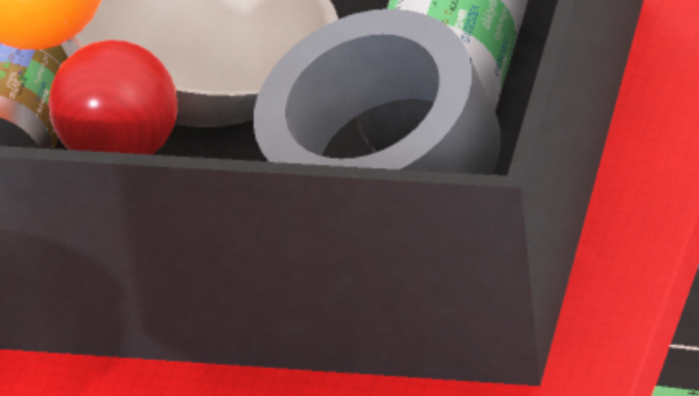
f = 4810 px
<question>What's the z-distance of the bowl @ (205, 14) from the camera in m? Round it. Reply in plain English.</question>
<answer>The bowl @ (205, 14) sits about 2.5 m away.</answer>
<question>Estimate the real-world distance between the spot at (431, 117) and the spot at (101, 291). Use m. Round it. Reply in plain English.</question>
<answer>0.2 m</answer>
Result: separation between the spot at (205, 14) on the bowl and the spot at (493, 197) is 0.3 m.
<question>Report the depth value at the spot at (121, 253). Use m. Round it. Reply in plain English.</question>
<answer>The camera is 2.1 m from the spot at (121, 253).</answer>
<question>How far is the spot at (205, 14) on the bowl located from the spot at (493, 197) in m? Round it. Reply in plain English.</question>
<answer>It comes to 0.3 m.</answer>
